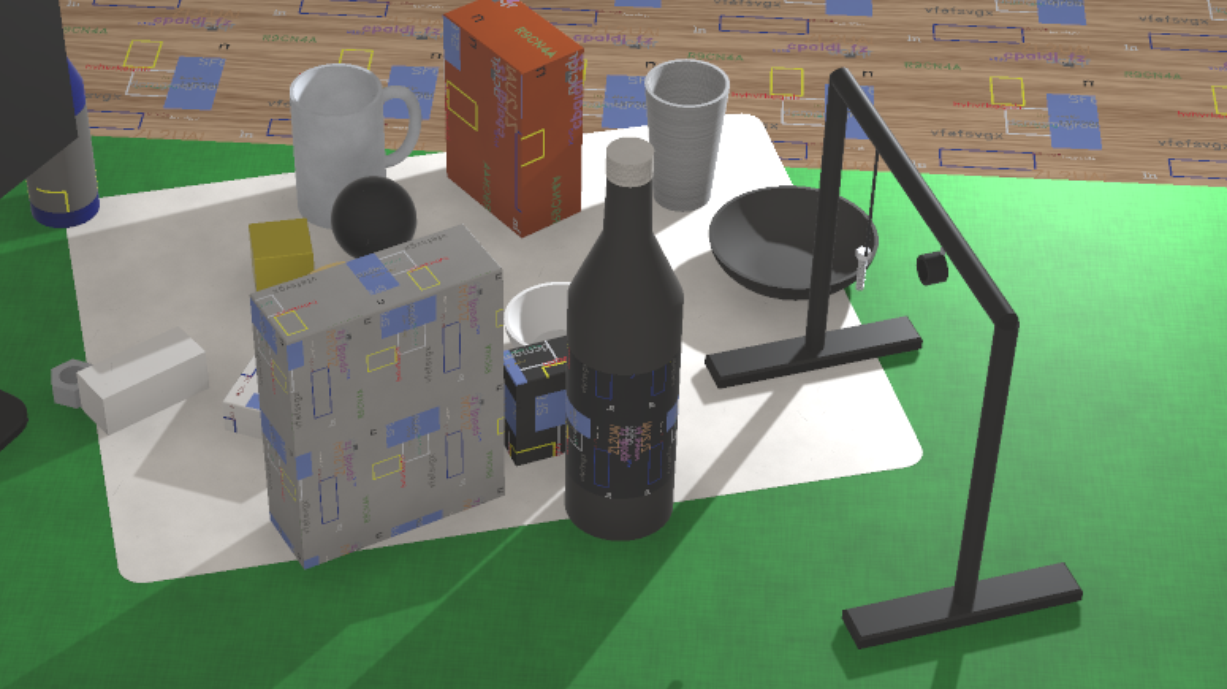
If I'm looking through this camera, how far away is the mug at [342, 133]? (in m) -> 2.04
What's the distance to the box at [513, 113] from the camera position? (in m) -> 2.01
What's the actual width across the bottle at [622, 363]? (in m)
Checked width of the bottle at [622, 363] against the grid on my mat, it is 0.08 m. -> 0.08
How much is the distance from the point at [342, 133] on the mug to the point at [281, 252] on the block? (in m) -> 0.12
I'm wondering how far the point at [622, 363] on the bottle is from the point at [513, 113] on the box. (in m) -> 0.39
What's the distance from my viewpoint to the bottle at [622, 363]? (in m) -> 1.86
